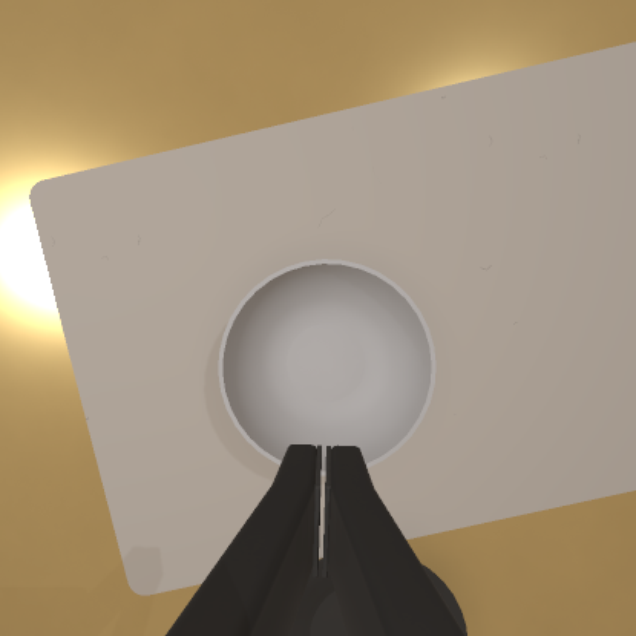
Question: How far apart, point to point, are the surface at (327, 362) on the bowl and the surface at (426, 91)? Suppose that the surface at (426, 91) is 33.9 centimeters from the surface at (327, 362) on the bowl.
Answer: 33.9 centimeters

